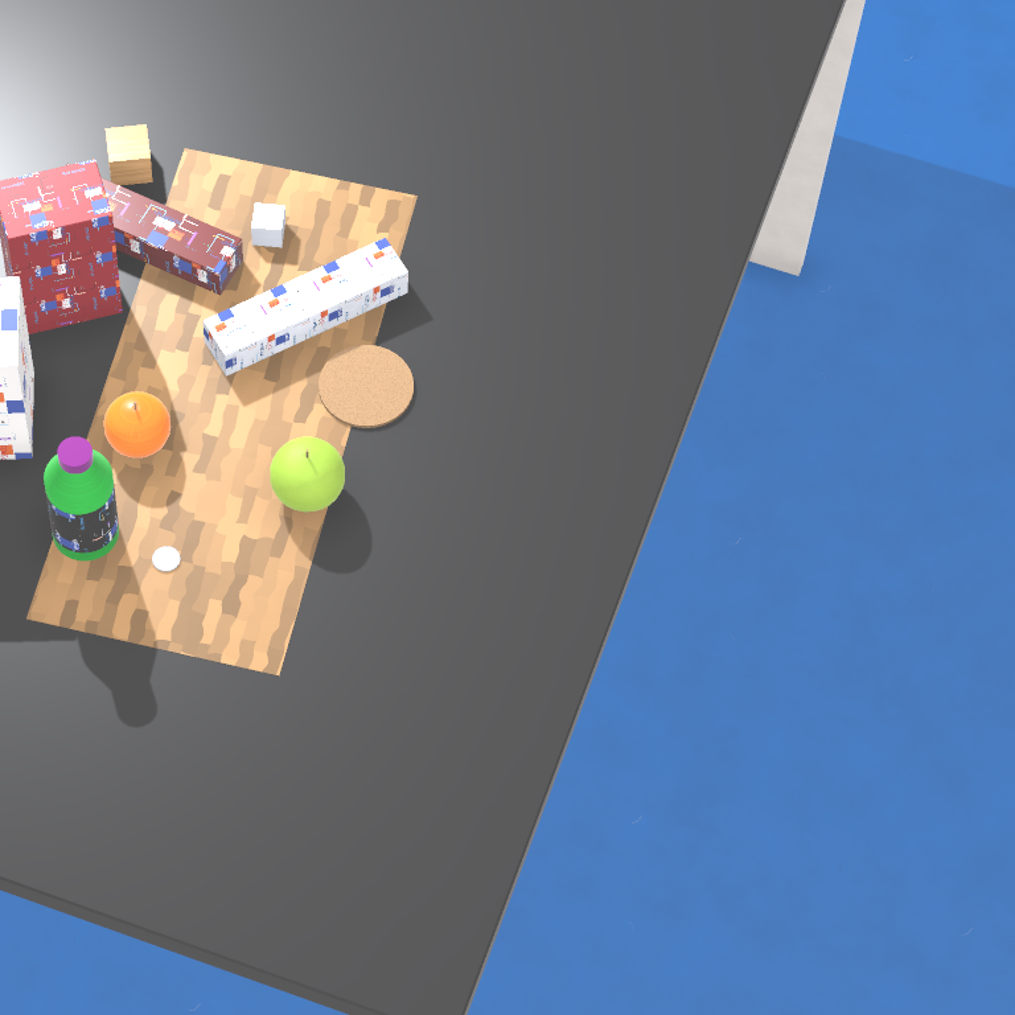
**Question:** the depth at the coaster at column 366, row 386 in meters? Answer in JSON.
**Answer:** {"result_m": 2.89}

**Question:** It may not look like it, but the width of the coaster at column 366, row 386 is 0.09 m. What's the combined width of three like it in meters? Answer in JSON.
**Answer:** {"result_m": 0.27}

